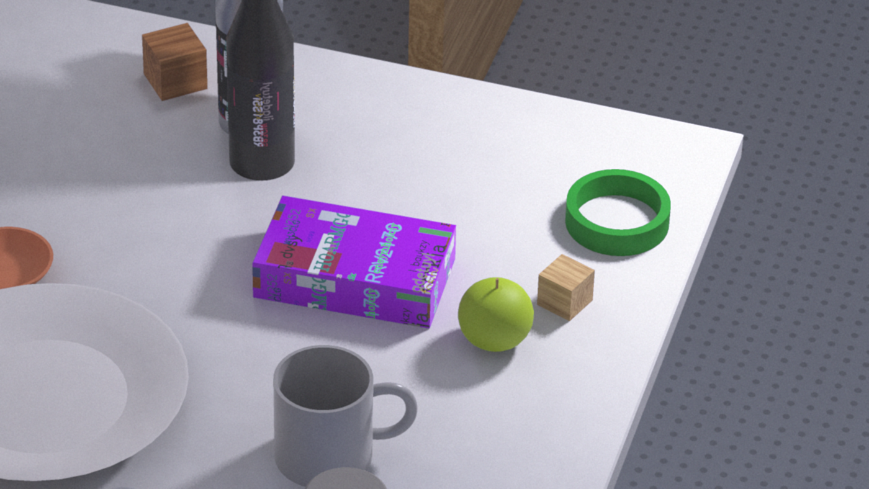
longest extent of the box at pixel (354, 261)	0.16 m
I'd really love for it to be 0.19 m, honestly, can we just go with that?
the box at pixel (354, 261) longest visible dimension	0.16 m
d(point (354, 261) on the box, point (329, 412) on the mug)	0.24 m
